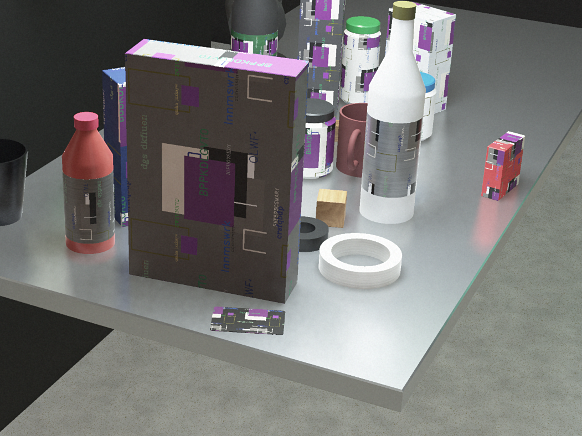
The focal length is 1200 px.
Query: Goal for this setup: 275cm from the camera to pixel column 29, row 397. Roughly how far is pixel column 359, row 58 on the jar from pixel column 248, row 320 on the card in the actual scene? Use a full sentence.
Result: The 3D distance between pixel column 359, row 58 on the jar and pixel column 248, row 320 on the card comes to 73cm.
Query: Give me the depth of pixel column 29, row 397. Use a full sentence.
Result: The camera is separated from pixel column 29, row 397 by 248cm.
